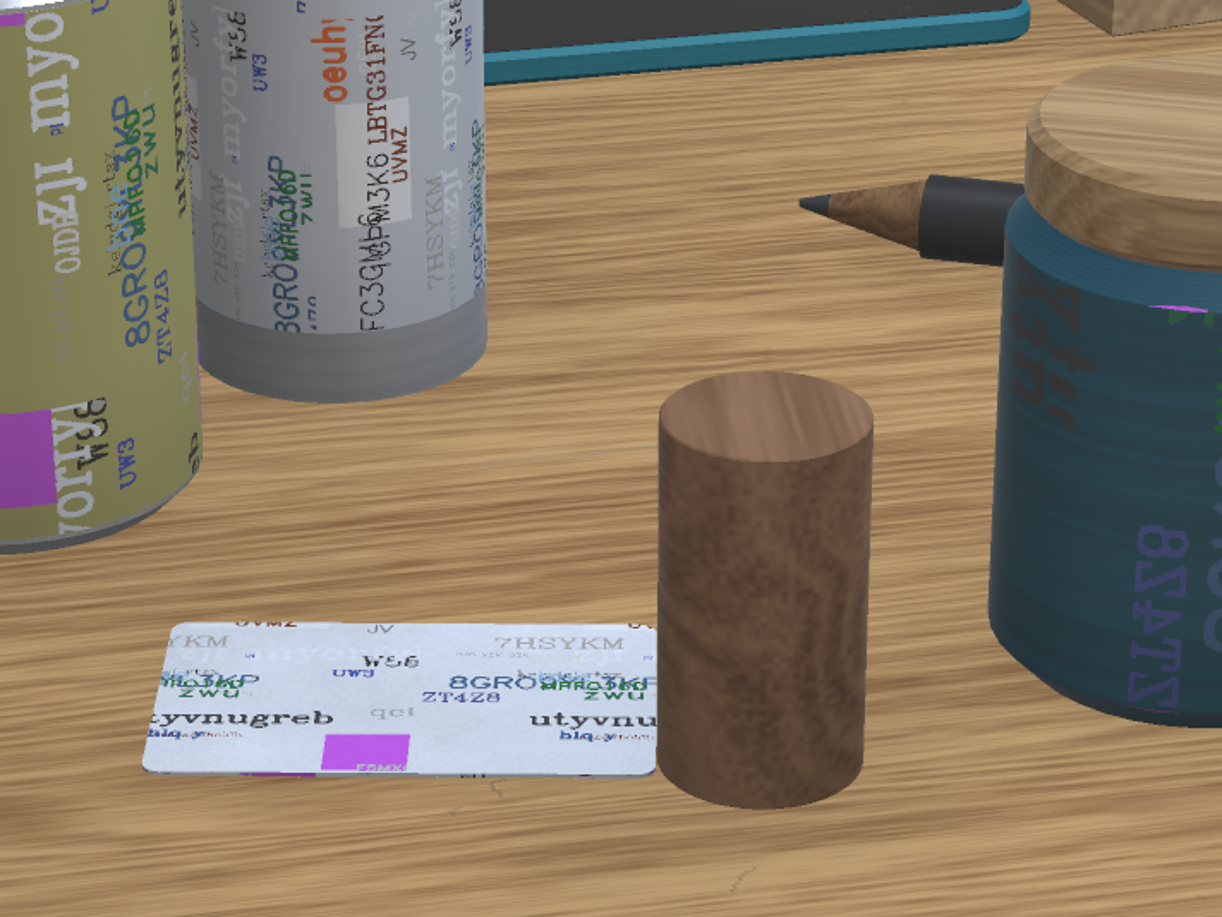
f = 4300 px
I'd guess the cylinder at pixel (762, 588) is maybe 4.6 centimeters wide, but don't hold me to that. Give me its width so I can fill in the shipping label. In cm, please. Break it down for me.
Distance from the camera ≈ 69.6 cm
Edge pixels: (658, 588), (867, 591)
Span in the image = √((867 - 658)² + (591 - 588)²) = 209 px
Real span = distance from the camera × span in the image / focal length = 69.6 × 209 / 4300 = 3.4 cm
